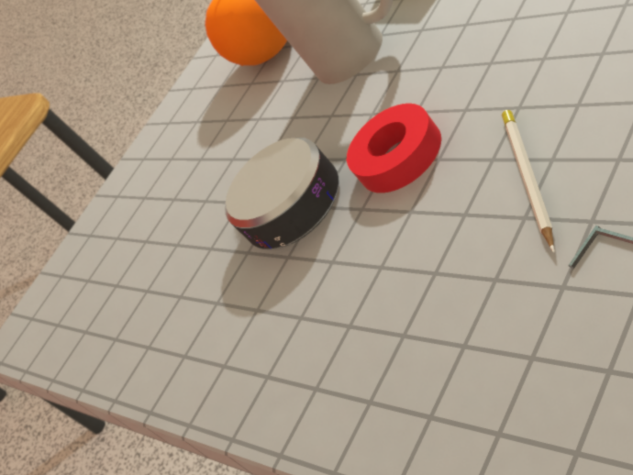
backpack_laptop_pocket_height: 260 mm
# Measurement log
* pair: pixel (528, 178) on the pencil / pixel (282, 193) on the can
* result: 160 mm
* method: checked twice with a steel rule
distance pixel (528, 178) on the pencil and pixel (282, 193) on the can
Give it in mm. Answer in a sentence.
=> The straight-line distance between pixel (528, 178) on the pencil and pixel (282, 193) on the can is 160 mm.
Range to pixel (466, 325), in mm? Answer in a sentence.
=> The camera is separated from pixel (466, 325) by 473 mm.
